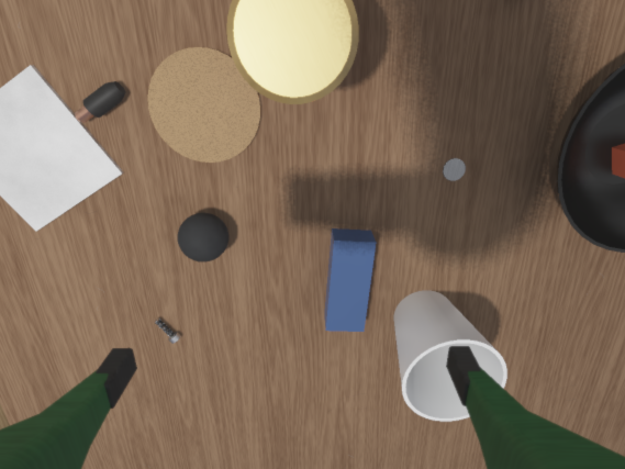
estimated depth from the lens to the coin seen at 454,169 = 0.348 metres
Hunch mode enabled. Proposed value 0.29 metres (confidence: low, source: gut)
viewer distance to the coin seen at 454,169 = 0.348 metres
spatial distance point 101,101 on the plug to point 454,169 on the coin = 0.292 metres
